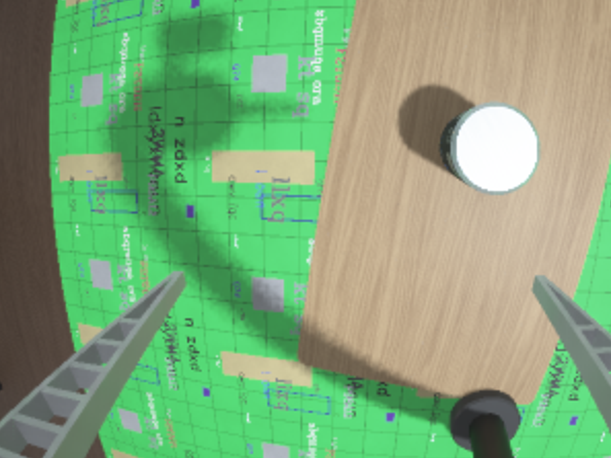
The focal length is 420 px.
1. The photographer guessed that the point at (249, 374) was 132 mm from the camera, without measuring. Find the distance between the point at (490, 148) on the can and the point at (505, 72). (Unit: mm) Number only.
142
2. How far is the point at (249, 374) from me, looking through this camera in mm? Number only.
517
